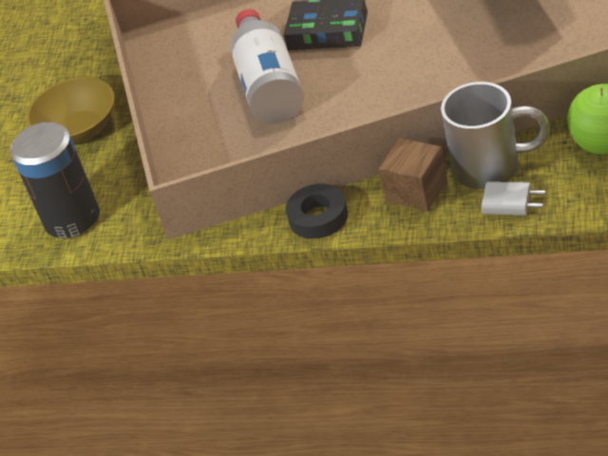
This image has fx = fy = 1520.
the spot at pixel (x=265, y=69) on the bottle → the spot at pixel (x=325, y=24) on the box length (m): 0.14
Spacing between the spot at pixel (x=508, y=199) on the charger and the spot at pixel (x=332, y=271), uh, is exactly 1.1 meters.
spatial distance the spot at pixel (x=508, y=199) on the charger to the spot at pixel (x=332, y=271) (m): 1.1
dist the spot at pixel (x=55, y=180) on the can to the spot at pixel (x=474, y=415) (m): 0.98
